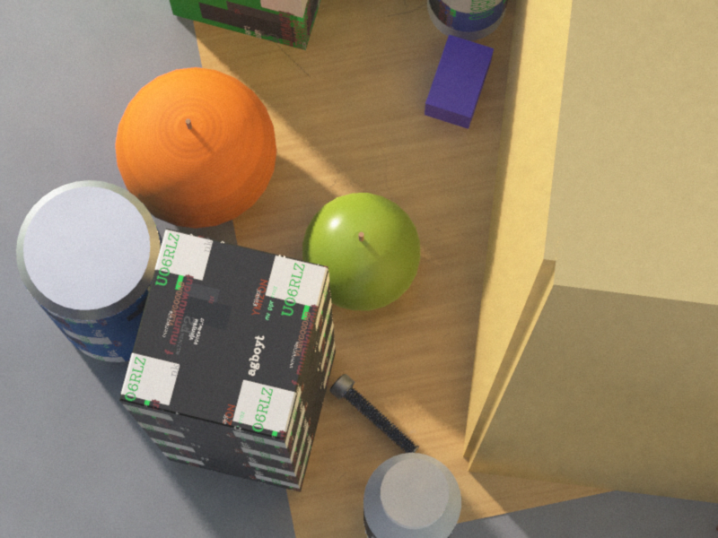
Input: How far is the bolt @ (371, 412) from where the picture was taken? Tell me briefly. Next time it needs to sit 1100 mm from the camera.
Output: Looks like 986 mm.
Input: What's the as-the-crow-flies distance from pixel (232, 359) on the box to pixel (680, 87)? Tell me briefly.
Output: 292 mm
